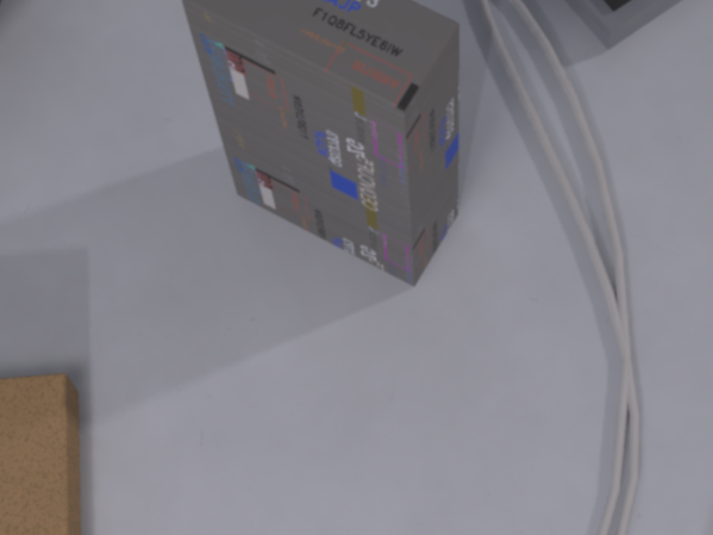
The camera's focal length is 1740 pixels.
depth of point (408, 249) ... 73.3 cm
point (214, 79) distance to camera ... 68.3 cm
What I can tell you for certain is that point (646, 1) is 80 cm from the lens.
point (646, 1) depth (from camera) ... 80 cm
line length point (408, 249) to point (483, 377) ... 6.8 cm
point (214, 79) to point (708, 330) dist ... 24.3 cm
